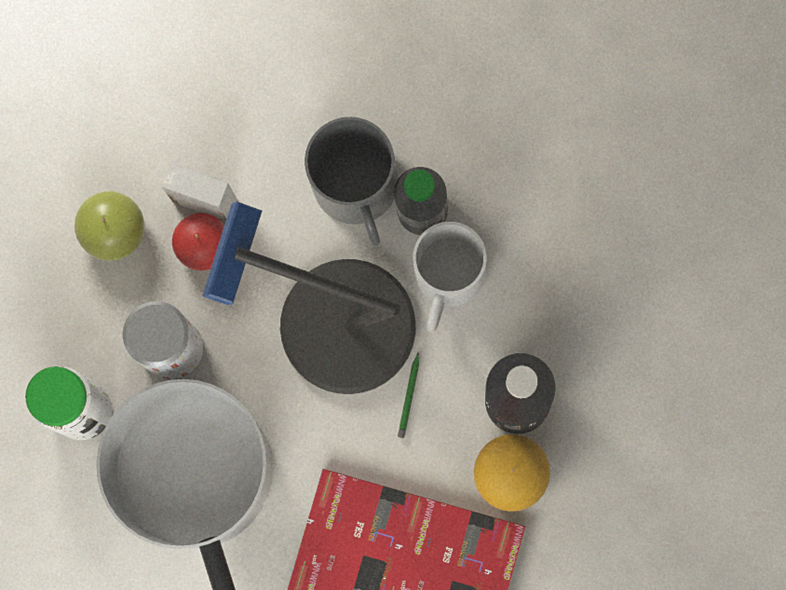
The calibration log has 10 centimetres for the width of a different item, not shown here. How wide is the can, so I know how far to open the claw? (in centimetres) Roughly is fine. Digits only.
6
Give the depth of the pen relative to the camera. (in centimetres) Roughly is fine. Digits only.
222
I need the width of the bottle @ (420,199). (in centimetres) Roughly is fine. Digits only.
5
